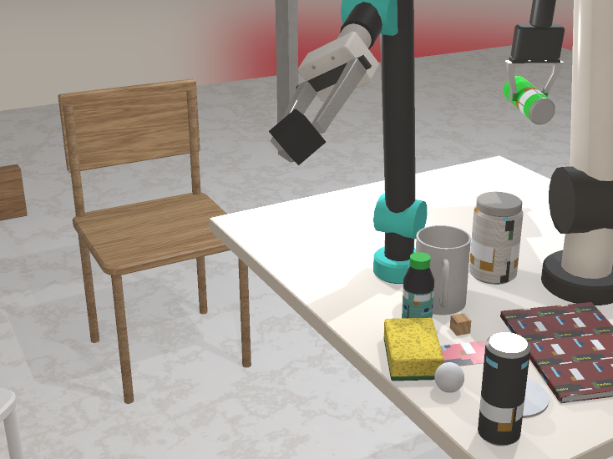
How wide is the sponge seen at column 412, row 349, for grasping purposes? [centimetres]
7.5 centimetres.
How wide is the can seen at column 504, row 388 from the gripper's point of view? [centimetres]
5 centimetres.
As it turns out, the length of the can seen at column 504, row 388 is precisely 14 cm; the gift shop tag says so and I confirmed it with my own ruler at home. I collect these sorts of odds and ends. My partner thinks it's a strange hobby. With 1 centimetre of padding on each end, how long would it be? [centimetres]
16 centimetres.
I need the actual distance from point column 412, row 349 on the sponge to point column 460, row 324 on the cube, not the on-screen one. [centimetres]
12 centimetres.
